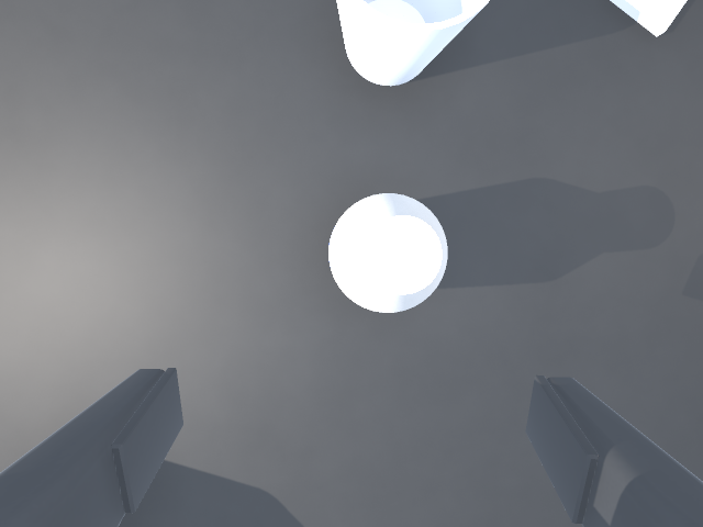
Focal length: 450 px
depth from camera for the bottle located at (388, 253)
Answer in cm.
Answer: Approx. 17 cm
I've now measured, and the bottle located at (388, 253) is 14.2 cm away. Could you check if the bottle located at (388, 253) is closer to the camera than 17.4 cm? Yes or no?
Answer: Yes
